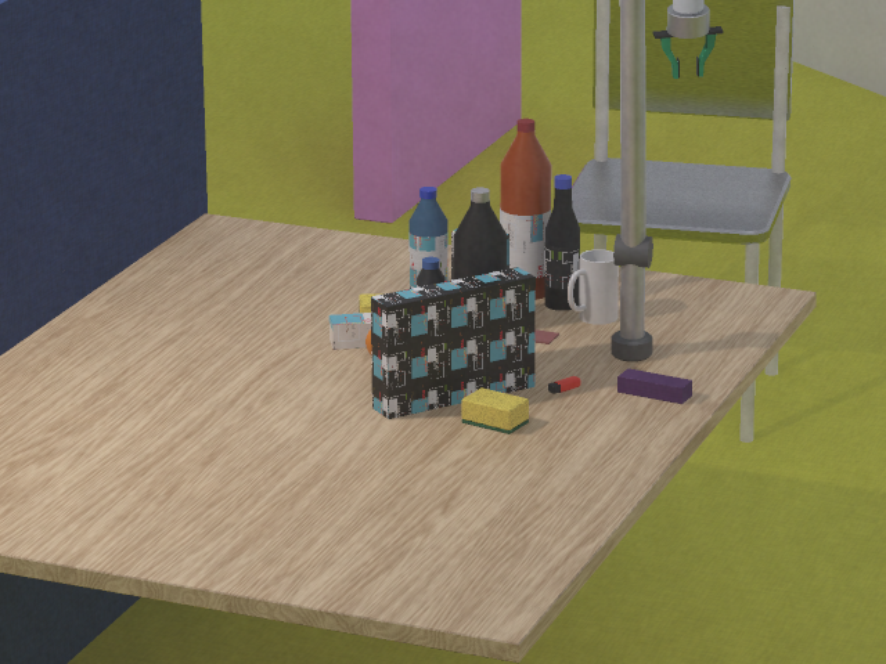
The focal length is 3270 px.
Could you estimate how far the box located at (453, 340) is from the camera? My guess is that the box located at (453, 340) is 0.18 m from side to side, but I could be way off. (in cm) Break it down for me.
Physical span ≈ 19.3 cm
Endpoints: (441, 282), (465, 397)
Apparent span = sqrt((465 - 441)^2 + (397 - 282)^2) = 117 px
Depth = focal length * physical span / apparent span = 3270 * 19.3 / 117 = 539.4 cm
